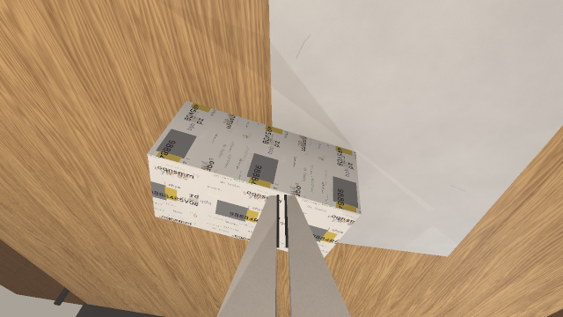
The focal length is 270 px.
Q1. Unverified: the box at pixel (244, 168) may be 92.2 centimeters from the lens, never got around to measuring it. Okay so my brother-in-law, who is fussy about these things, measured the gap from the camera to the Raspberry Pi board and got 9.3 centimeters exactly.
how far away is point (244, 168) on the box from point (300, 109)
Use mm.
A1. 71 millimetres

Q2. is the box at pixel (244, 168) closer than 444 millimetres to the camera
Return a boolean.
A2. true

